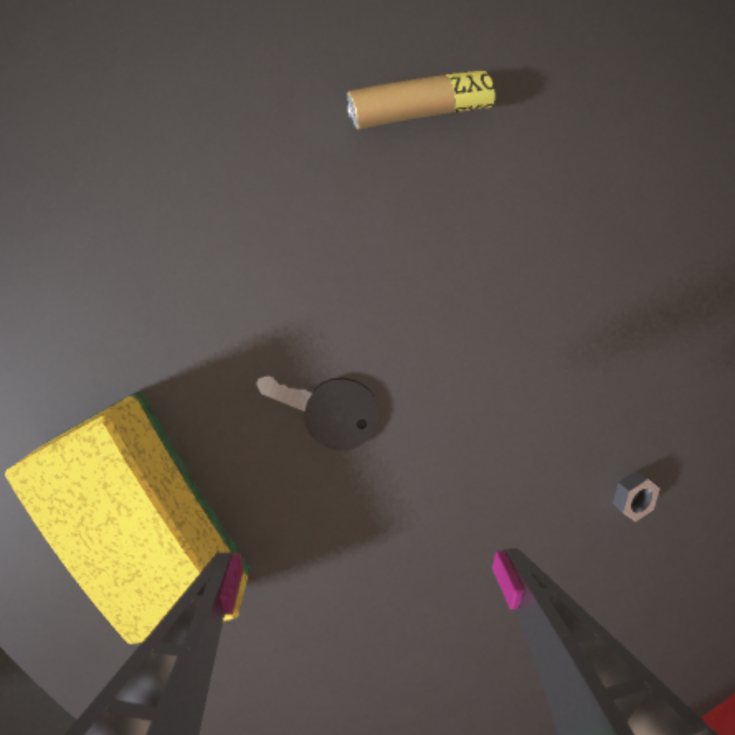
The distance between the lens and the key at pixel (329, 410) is 0.17 metres.
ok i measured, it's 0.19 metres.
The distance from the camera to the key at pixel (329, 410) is 0.19 metres.
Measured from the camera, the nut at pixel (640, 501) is 0.213 metres away.
